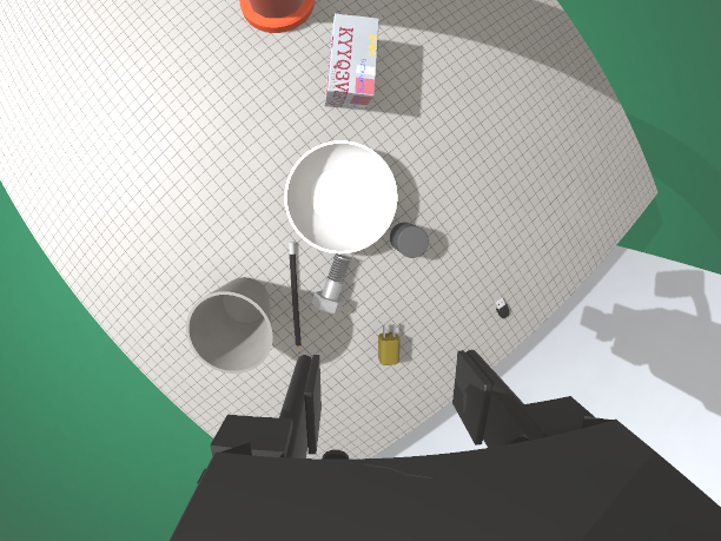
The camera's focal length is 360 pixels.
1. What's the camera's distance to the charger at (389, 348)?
Approx. 43.3 centimeters
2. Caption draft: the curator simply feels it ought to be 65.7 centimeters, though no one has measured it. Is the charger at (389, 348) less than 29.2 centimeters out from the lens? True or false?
False
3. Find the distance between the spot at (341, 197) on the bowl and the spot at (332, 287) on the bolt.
Approx. 10.2 centimeters
